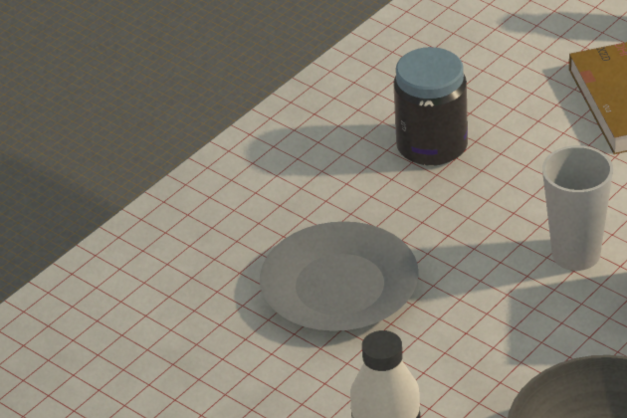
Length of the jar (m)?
About 0.12 m.
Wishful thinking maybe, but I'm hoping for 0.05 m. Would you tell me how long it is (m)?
It comes to about 0.12 m.
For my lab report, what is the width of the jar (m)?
That'd be about 0.07 m.
